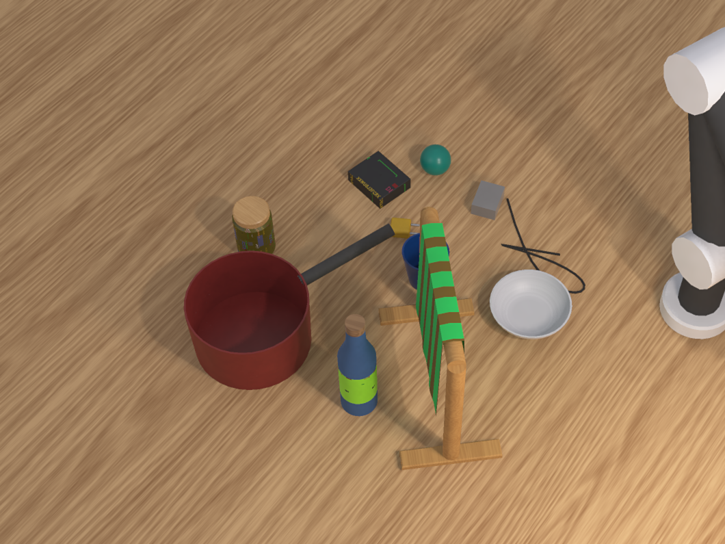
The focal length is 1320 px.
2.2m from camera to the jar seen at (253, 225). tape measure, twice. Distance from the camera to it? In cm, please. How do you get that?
Depth = 220.0 cm (as stated)
So the depth is 220.0 cm.
